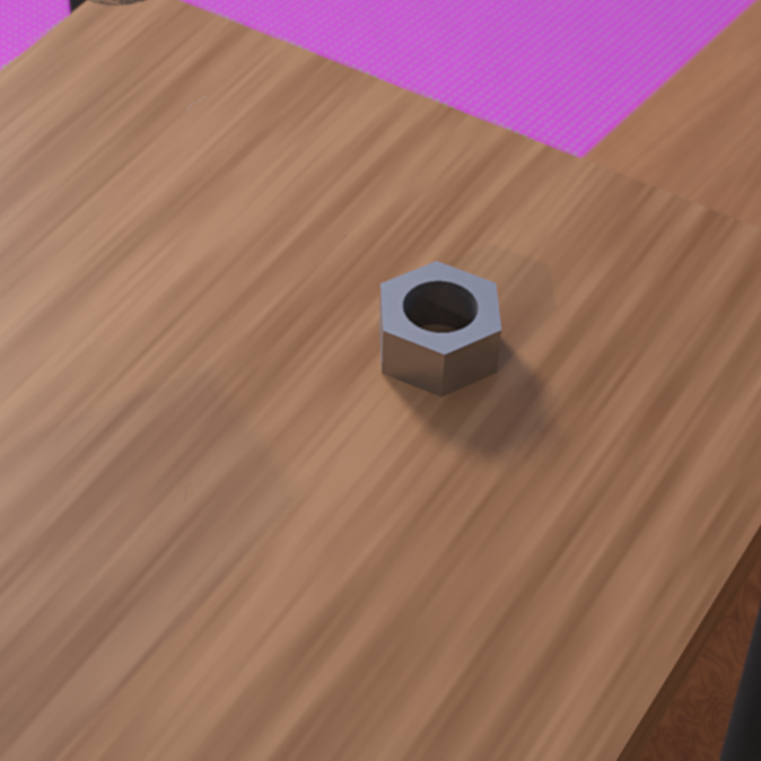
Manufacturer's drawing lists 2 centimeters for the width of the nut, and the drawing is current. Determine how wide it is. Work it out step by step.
Actual span = 2.0 cm (from the question)
No estimate is needed, so the answer is 2.0 cm.
